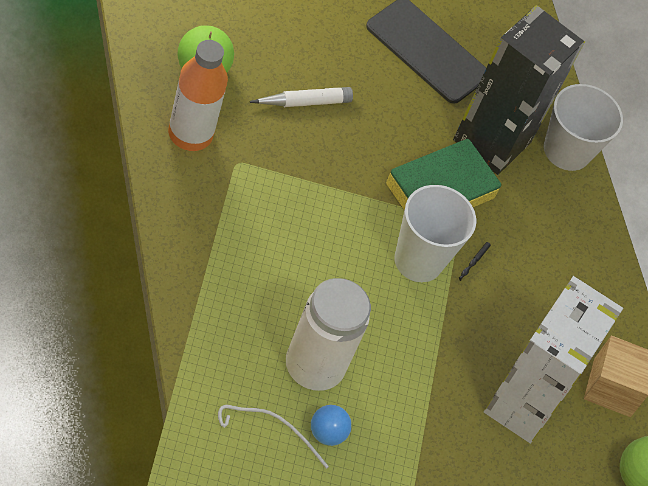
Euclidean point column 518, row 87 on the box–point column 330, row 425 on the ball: 0.45 m
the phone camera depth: 2.08 m
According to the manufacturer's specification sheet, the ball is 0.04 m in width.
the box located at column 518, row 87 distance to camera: 1.81 m
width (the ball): 0.04 m
